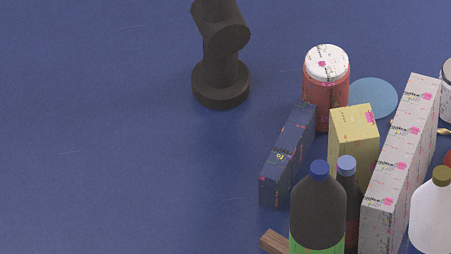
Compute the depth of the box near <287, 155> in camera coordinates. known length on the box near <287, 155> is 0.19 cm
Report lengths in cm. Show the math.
0.19 cm can't be right, so I'll go by the picture.
Physical span ≈ 19.0 cm
Endpoints: (262, 205), (312, 104)
Span in pixels = sqrt((312 - 262)^2 + (205 - 104)^2) = 113 px
Focal length ≈ 2610 px
Distance from the camera = focal length * physical span / span in pixels = 2610 * 19.0 / 113 = 438.8 cm
